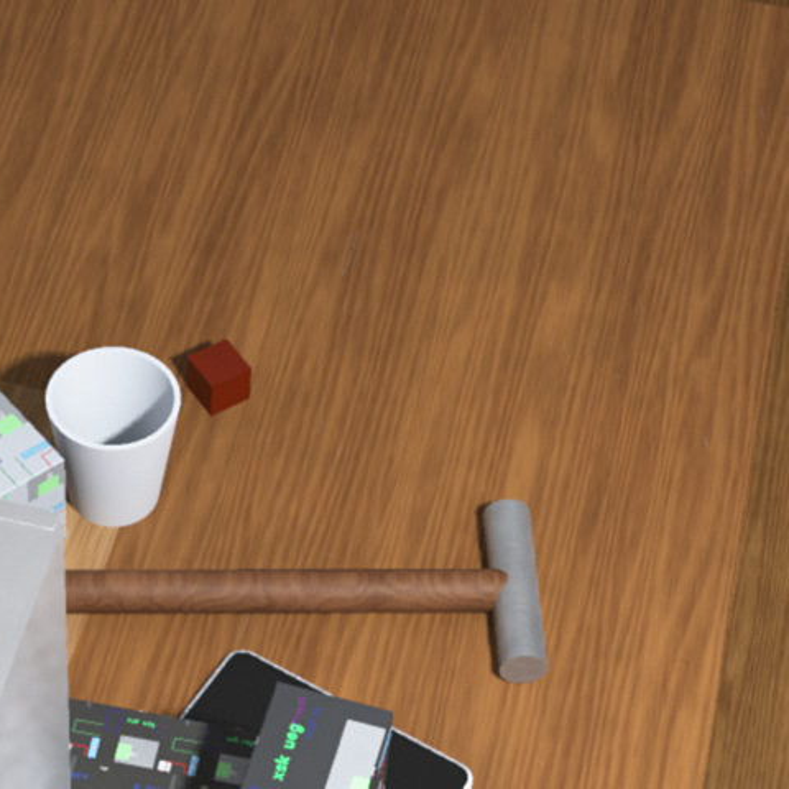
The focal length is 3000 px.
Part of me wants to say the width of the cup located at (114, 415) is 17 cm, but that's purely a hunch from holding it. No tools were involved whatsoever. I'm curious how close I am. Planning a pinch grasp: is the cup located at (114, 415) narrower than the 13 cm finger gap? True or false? True
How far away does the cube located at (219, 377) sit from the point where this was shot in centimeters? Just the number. 179
